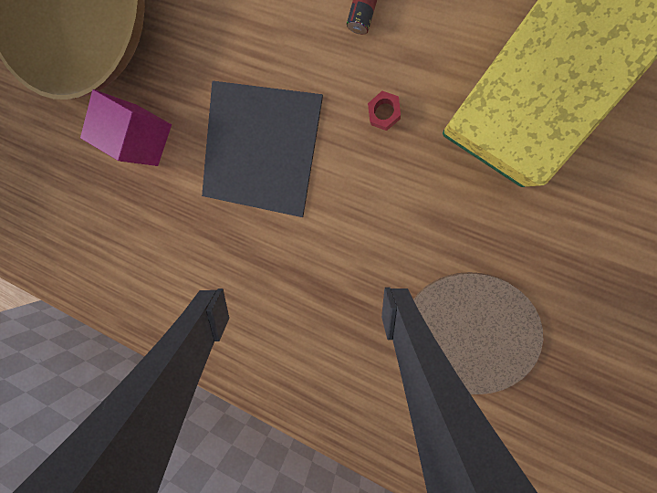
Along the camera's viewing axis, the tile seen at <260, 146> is 21.3 centimeters out.
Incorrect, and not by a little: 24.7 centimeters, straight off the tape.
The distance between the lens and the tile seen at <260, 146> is 24.7 centimeters.
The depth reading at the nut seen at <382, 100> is 21.5 centimeters.
